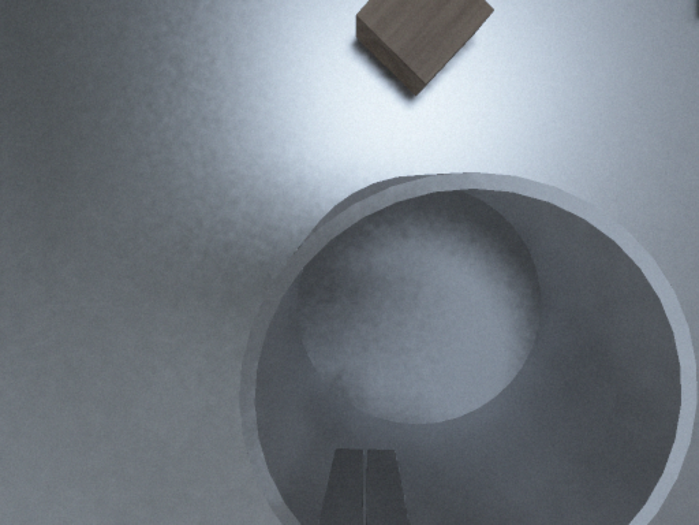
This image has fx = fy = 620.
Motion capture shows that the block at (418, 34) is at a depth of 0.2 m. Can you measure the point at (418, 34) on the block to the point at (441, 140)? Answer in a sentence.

The Euclidean distance from the point at (418, 34) on the block to the point at (441, 140) measures 0.046 m.

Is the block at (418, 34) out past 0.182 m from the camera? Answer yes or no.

Yes

